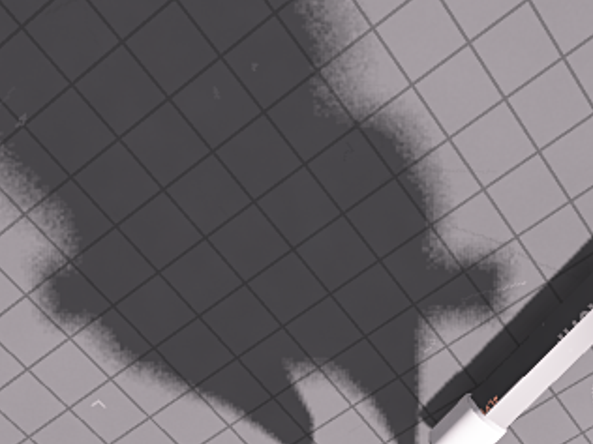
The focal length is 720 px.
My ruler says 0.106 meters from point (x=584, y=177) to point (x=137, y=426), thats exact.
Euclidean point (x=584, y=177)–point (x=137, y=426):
0.106 meters
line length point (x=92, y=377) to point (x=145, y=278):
0.026 meters
